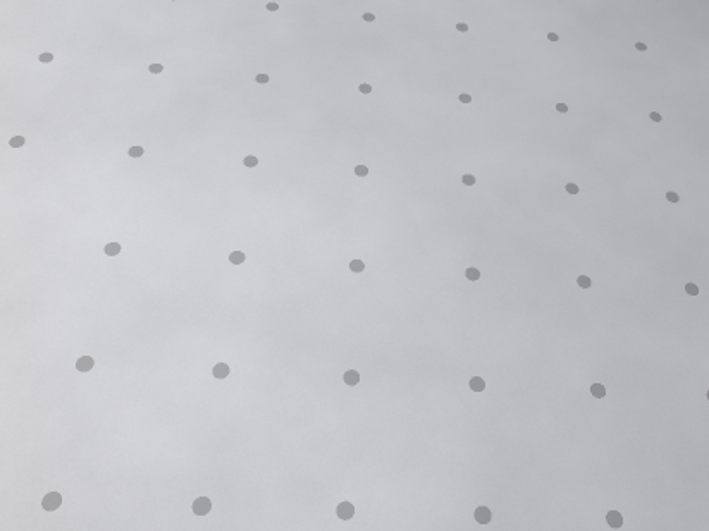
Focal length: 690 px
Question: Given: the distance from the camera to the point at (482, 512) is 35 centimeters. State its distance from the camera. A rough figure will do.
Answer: 35 centimeters.

